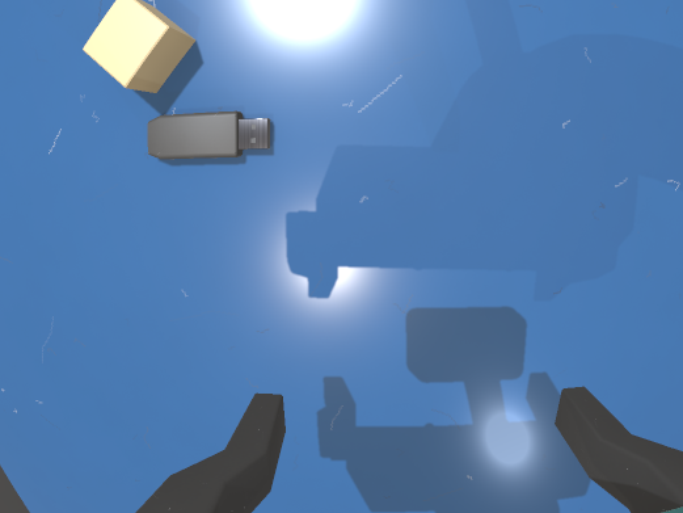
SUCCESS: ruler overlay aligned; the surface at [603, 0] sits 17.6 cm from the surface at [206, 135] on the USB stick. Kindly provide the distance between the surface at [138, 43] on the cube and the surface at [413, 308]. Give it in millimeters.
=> 153 mm.
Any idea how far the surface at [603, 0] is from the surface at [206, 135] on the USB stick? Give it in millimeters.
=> 176 mm.
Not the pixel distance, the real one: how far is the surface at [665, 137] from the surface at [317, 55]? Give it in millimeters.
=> 156 mm.
